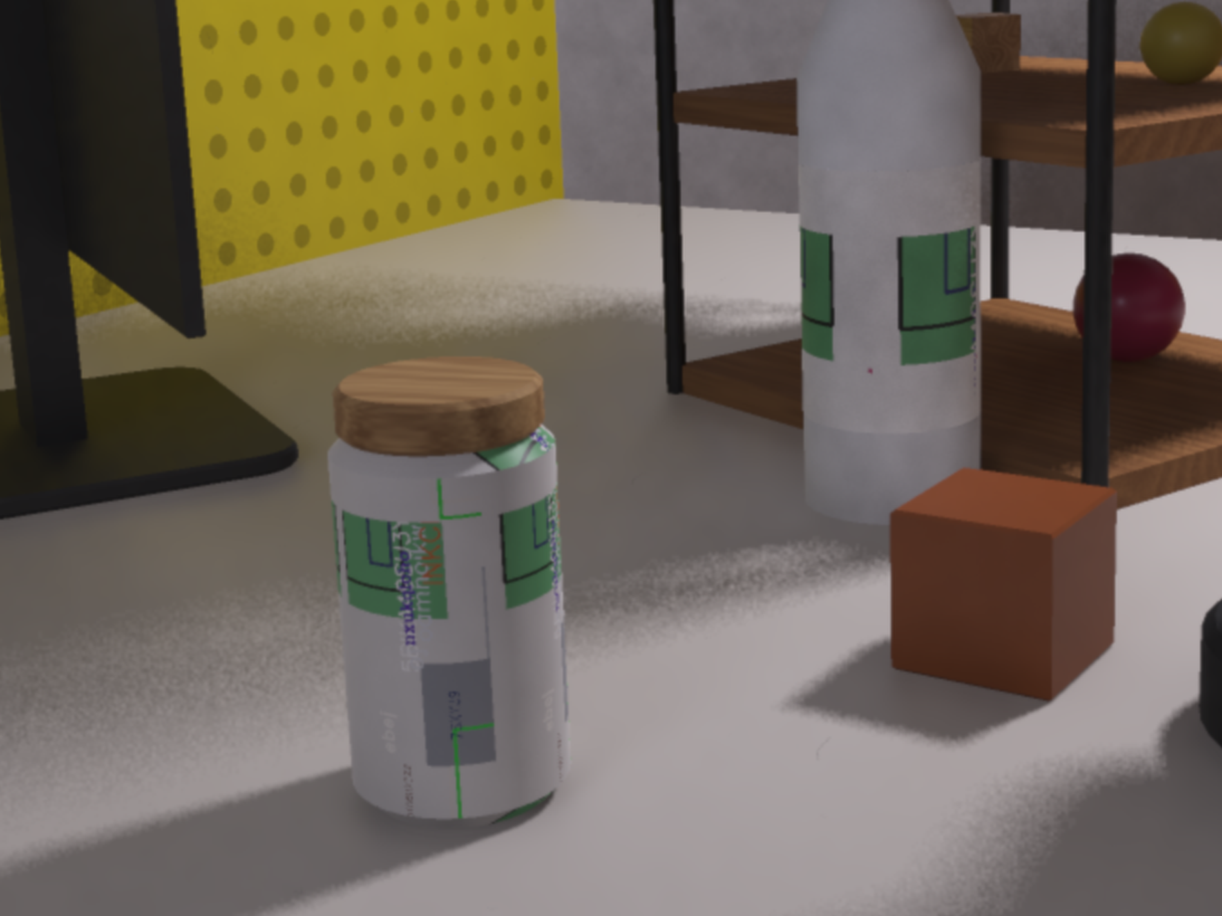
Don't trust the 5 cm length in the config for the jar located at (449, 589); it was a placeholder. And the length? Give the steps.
Depth ≈ 56.1 cm
Endpoints: (436, 357), (462, 825)
Apparent span = √((462 - 436)² + (825 - 357)²) = 469 px
Focal length ≈ 1920 px
True span = depth · apparent span / focal length = 56.1 · 469 / 1920 = 13.7 cm
